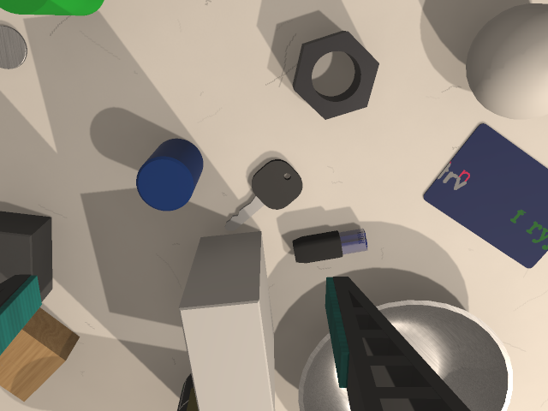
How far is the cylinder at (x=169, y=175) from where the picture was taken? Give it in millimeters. 252 mm.
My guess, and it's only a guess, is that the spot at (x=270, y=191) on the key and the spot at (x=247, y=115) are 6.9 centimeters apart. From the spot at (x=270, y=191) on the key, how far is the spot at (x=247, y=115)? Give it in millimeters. 45 mm.
